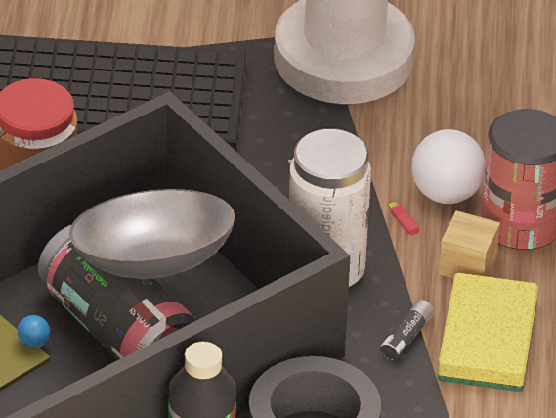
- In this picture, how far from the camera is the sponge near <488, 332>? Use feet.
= 11.1
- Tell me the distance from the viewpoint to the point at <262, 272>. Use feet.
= 11.3
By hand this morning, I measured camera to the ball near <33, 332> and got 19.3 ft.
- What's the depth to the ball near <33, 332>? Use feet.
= 19.3
